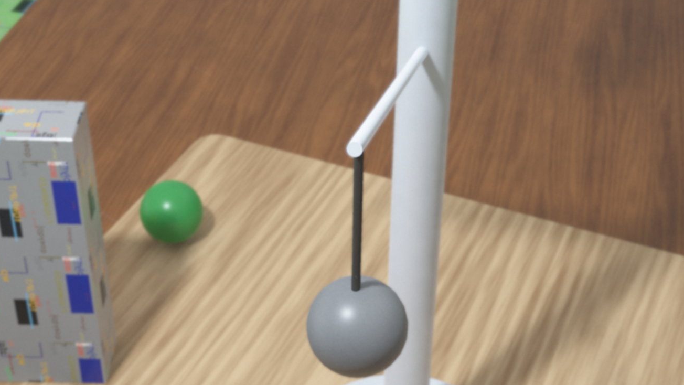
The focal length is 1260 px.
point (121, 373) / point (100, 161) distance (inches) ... 9.3
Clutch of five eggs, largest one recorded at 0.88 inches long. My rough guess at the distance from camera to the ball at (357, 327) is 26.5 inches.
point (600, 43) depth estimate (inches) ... 44.5
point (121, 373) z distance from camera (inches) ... 30.9
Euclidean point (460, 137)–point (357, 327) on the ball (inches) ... 23.1
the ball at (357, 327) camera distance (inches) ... 17
